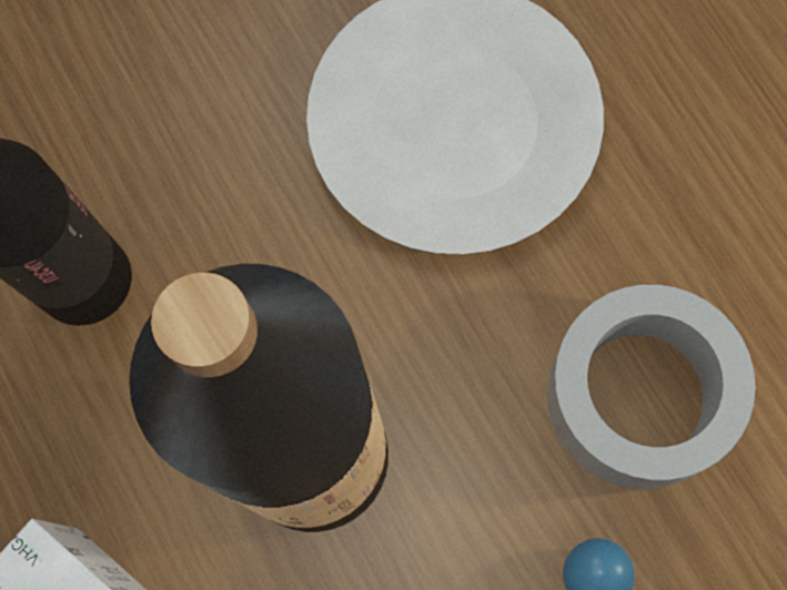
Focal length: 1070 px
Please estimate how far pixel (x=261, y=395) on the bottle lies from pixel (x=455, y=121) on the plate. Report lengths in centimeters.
36.3
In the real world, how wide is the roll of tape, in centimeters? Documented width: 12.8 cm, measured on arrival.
12.8
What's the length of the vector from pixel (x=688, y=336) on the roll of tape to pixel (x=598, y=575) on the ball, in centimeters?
16.2
